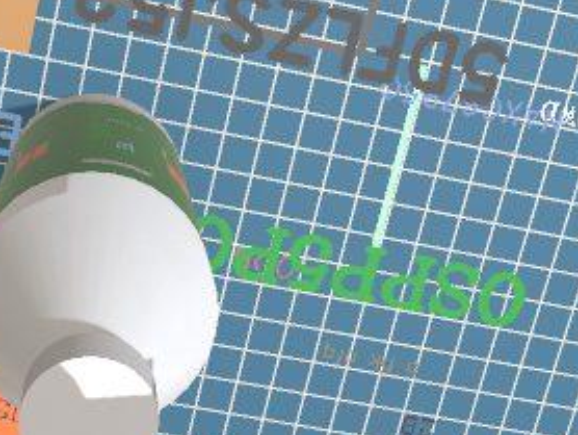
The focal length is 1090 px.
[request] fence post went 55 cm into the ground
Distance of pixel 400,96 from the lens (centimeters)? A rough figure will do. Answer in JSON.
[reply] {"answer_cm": 43}
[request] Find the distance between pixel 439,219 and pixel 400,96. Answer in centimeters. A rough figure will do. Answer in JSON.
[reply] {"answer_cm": 5}
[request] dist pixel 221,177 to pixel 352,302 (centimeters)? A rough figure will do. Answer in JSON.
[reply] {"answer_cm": 8}
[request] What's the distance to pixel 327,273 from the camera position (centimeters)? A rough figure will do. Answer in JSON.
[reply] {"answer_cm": 45}
